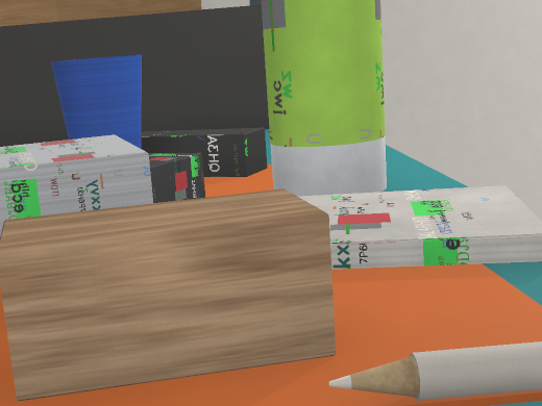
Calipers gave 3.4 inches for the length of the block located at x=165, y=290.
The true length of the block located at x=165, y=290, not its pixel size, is 3.4 inches.
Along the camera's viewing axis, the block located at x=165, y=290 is 9 inches out.
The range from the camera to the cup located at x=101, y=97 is 21 inches.
